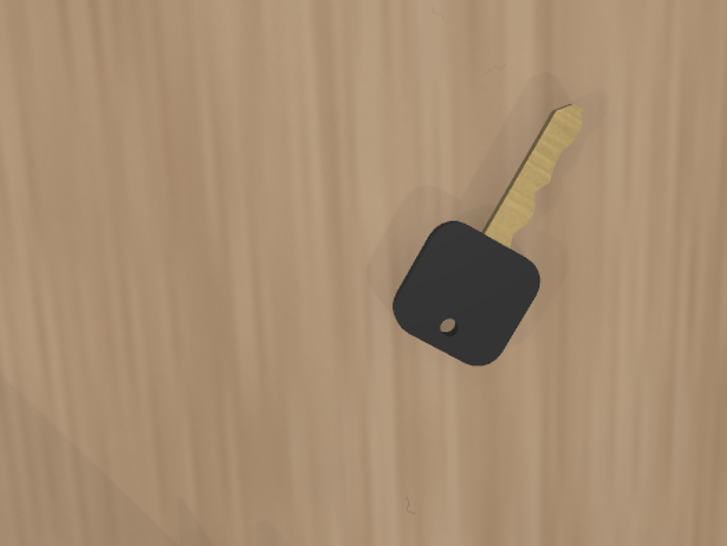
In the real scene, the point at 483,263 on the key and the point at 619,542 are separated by 0.08 metres, point to point.
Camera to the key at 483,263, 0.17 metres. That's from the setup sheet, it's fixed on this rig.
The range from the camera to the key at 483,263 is 0.17 metres.
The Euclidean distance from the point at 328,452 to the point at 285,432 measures 0.01 metres.
